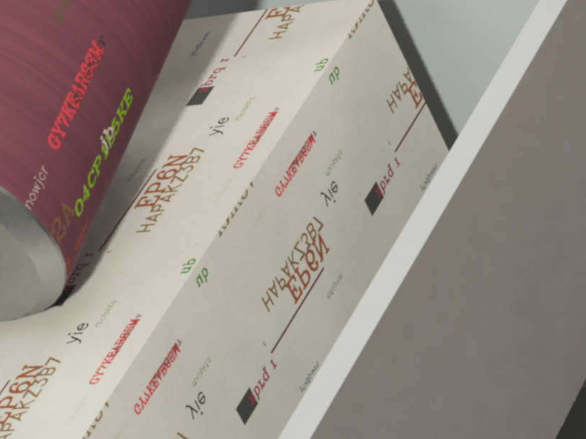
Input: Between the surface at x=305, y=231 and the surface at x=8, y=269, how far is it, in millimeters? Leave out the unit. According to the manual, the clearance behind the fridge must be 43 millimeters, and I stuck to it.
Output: 82
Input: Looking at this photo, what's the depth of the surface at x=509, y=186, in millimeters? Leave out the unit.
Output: 682
